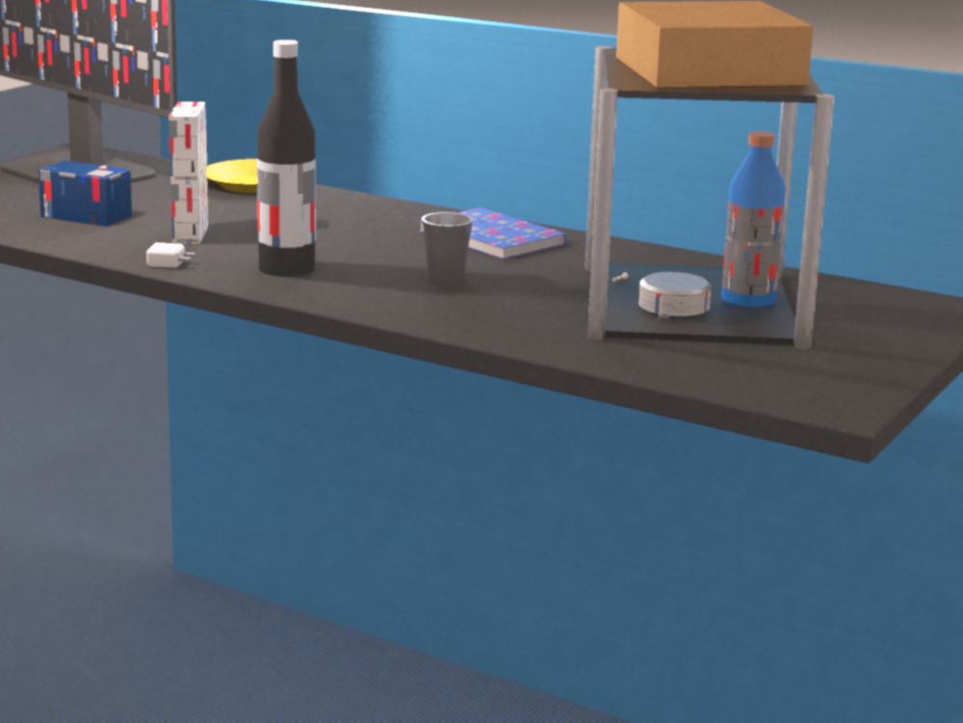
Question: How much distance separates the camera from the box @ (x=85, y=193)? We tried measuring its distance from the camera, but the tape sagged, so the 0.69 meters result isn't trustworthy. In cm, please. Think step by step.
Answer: Real size ≈ 8.5 cm
Endpoints: (81, 222), (89, 164)
Apparent size = sqrt((89 - 81)^2 + (222 - 164)^2) = 59 px
Focal length ≈ 1760 px
Distance from the camera = focal length * real size / apparent size = 1760 * 8.5 / 59 = 253.6 cm
